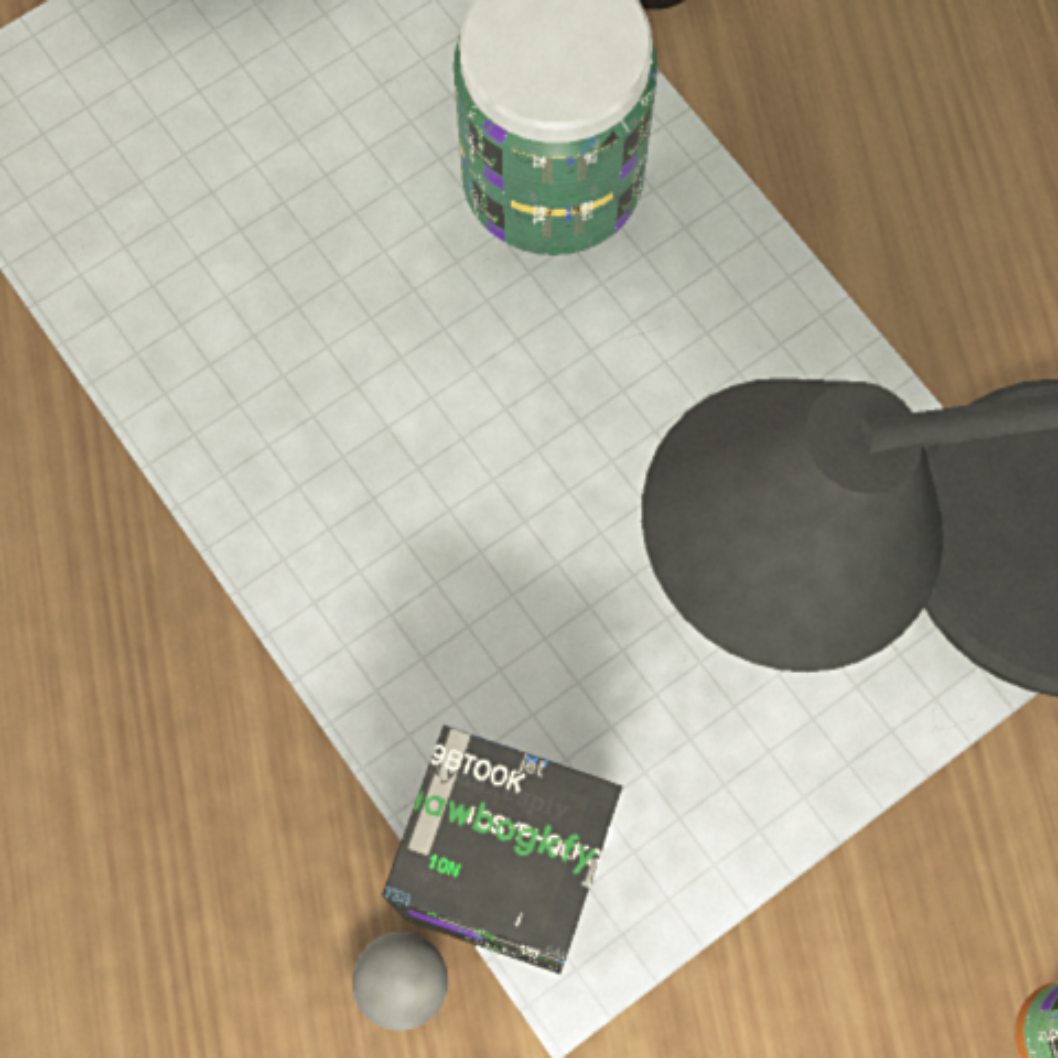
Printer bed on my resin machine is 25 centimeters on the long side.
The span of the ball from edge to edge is 4 centimeters.
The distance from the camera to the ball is 71 centimeters.
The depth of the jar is 73 centimeters.
